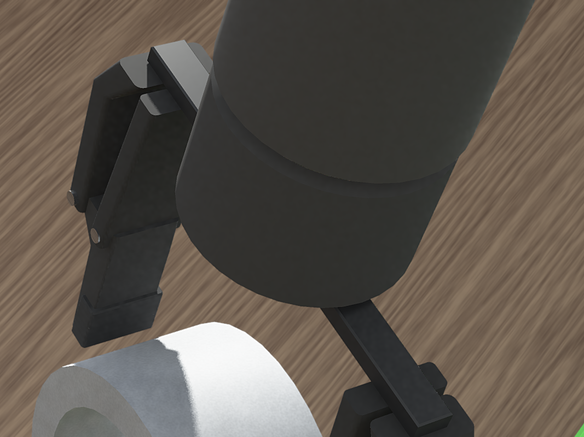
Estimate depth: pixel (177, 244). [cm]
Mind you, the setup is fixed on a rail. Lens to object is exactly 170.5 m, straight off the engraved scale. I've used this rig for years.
About 170.5 cm, going by the photo. Is 170.5 m a typo?
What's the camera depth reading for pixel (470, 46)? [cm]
44 cm
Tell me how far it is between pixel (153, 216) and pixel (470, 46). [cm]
17.1 cm
